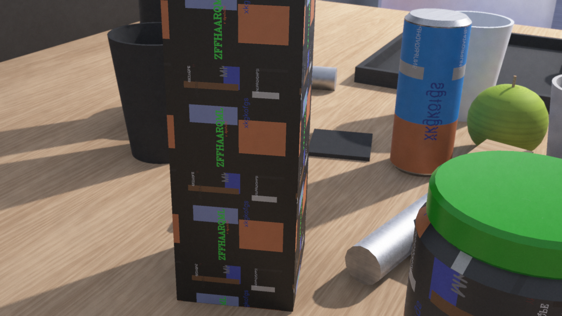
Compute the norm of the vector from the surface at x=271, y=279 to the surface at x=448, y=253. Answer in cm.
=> Roughly 15.6 centimetres.
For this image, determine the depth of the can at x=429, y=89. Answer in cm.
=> 51.6 centimetres, roughly.
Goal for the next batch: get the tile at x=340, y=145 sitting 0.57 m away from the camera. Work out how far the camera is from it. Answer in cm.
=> It's about 60 centimetres away.
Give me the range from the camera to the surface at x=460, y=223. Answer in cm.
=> That's 22.9 centimetres.
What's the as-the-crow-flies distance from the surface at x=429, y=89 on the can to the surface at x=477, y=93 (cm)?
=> Around 16.2 centimetres, point to point.
